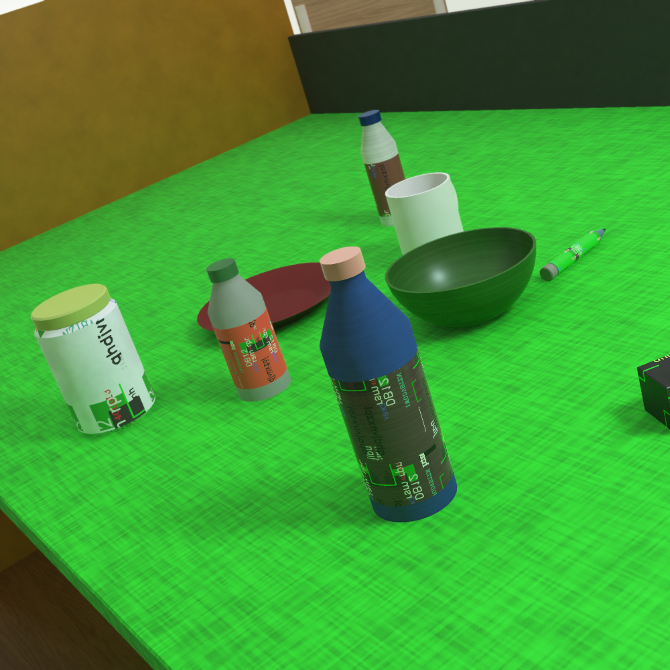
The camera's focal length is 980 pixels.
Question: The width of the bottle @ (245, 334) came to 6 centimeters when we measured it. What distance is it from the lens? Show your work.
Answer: Physical span = 6.0 cm (your figure)
Endpoints: (217, 339), (270, 319)
Span in the image = sqrt((270 - 217)**2 + (339 - 319)**2) = 57 px
Distance = focal length * physical span / span in the image = 980 * 6.0 / 57 = 103.2 cm
